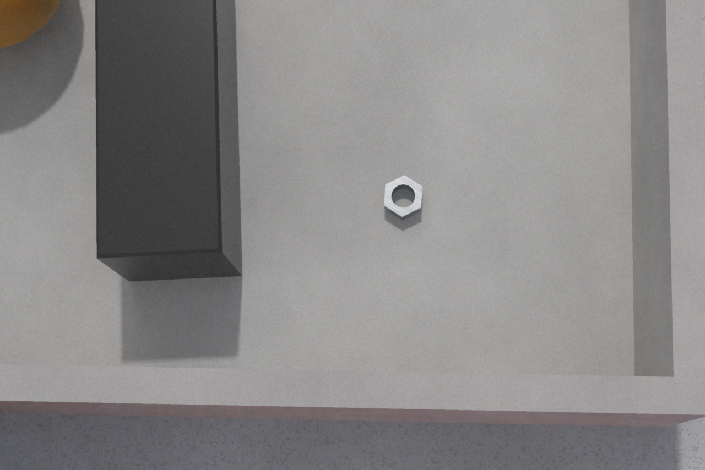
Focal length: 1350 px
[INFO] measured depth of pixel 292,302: 469 millimeters
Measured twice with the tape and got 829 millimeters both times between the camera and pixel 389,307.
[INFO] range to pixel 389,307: 829 millimeters
